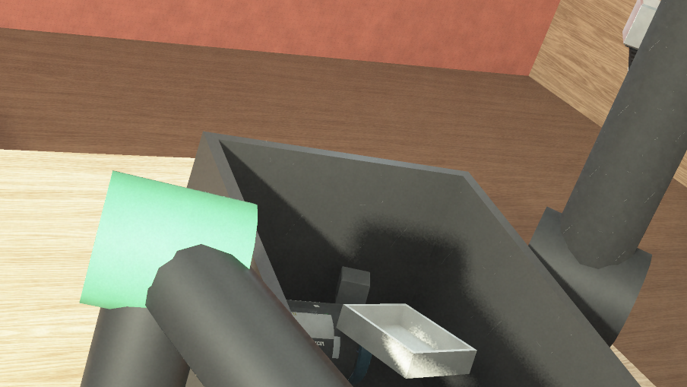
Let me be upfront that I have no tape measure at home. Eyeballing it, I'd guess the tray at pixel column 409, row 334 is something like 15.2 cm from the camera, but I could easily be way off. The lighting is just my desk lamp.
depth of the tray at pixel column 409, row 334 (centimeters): 102.9
